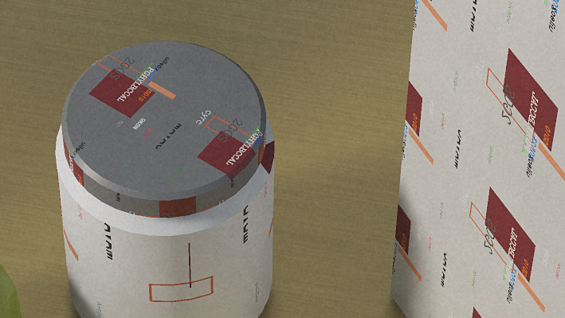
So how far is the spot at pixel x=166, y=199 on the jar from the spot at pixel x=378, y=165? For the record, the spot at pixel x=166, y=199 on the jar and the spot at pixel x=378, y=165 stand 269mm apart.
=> 269mm
